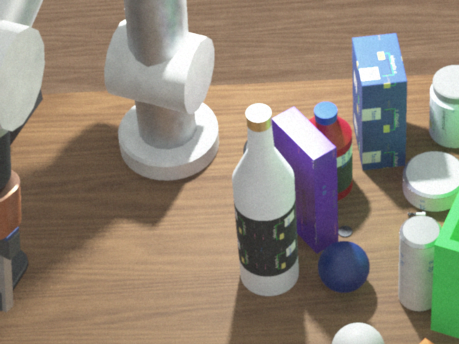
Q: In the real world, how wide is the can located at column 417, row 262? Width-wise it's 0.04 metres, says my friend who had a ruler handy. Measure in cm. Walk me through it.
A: True size = 4.0 cm (from the question)
Answer: 4.0 cm
